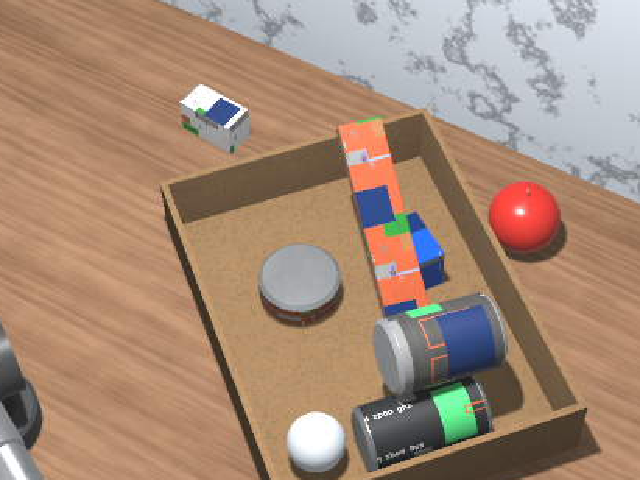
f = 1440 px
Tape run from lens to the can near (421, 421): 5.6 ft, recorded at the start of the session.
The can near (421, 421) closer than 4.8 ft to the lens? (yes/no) No.
